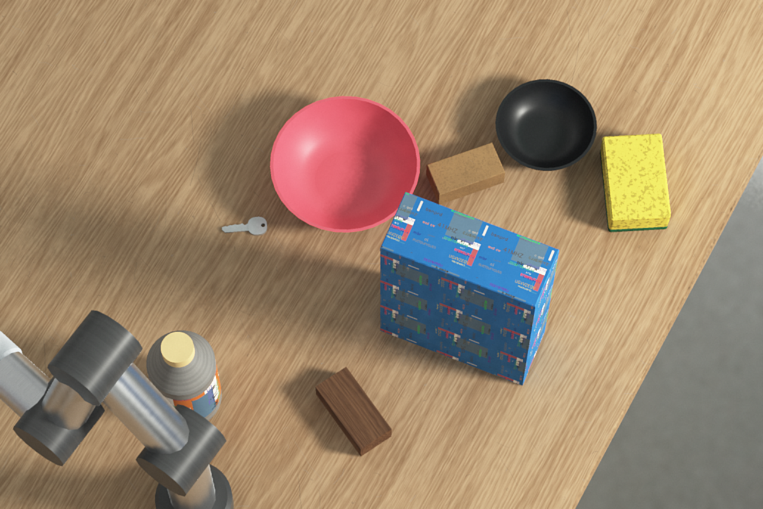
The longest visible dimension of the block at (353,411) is 8cm.
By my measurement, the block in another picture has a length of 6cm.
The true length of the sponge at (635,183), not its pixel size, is 10cm.
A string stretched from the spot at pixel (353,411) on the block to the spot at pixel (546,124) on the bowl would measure 37cm.
